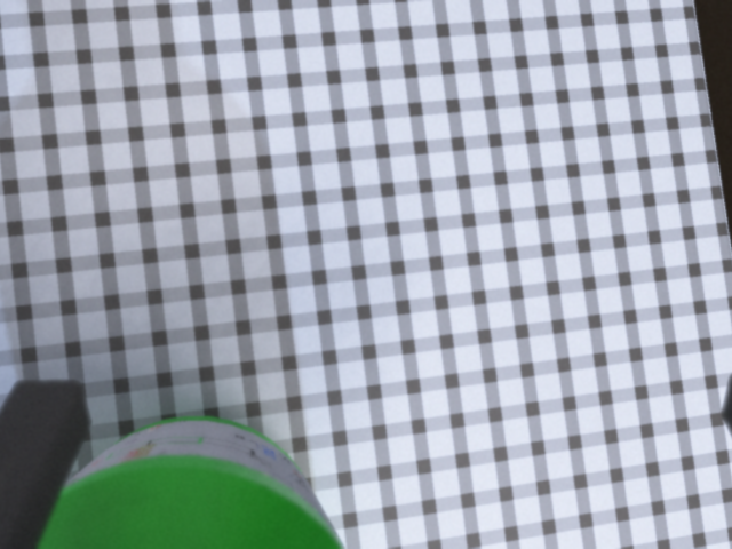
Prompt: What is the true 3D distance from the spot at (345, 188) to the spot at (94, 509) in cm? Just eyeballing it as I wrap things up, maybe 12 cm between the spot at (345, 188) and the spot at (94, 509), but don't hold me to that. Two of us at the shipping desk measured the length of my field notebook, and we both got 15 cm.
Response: 12.3

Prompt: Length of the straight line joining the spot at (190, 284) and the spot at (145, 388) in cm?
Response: 2.7

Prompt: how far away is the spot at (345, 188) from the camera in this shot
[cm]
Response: 22.7

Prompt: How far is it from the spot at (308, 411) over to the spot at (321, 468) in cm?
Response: 1.4

